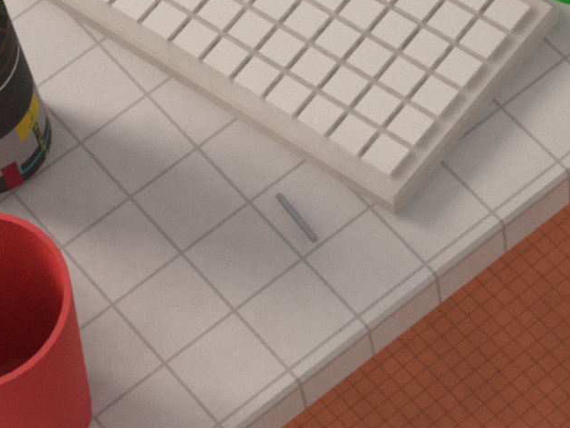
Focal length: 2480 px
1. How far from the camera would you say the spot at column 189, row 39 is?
118.4 centimeters
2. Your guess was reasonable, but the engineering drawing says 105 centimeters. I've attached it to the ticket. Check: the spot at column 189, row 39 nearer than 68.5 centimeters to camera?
nope
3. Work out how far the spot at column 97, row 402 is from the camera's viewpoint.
98.8 centimeters
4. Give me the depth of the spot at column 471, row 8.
104.1 centimeters
